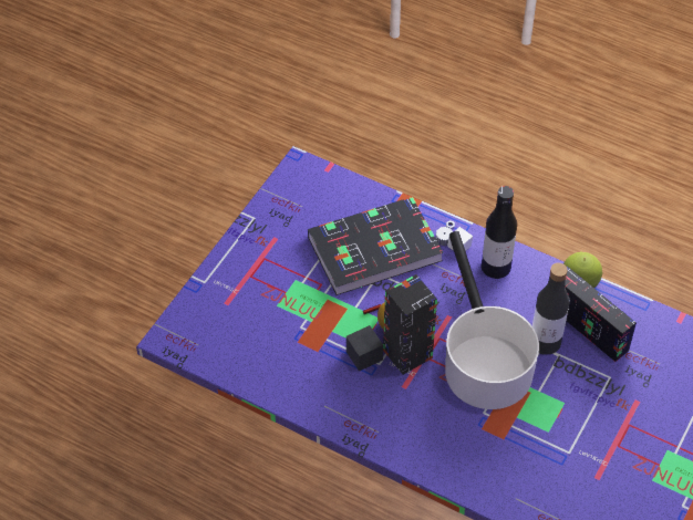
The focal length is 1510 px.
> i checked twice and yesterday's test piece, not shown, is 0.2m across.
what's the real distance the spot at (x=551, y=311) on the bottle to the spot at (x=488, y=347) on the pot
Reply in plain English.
Roughly 0.17m in a straight line.
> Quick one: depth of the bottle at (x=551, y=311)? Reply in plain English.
The bottle at (x=551, y=311) sits about 2.76m away.
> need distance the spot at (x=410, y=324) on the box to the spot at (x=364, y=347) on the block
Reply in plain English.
My estimate is 0.14m.
